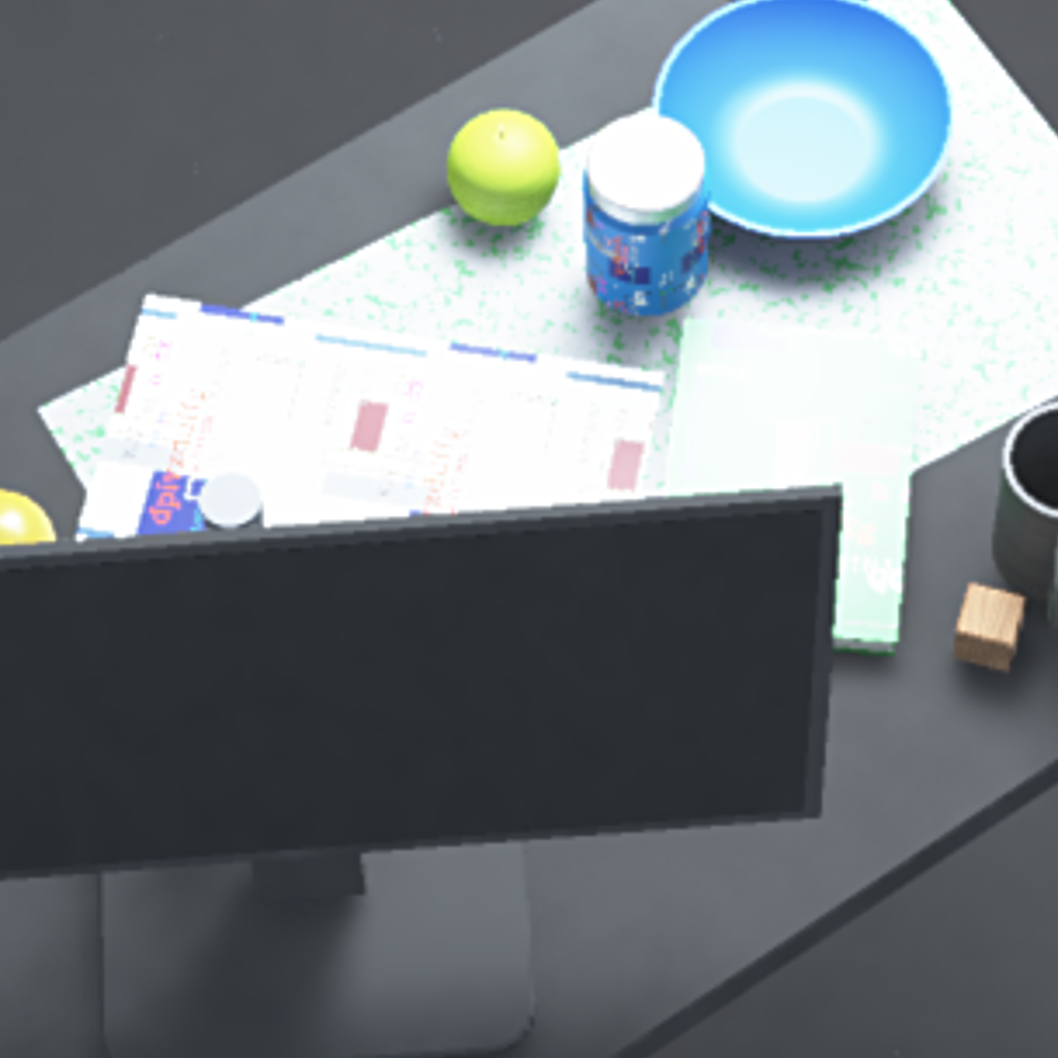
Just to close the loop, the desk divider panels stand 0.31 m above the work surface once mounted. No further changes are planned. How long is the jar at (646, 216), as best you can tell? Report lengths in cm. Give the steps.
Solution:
Depth ≈ 214.1 cm
Edges: (645, 116), (645, 313)
Apparent size = 313 − 116 = 197 px
Focal length ≈ 3880 px
Actual size = depth × apparent size / focal length = 214.1 × 197 / 3880 = 10.9 cm
